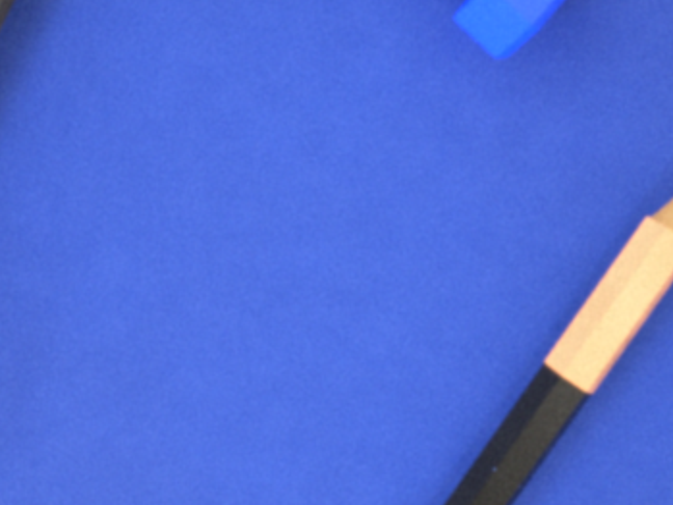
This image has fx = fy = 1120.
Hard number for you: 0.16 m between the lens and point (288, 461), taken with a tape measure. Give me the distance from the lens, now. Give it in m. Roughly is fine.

0.16 m

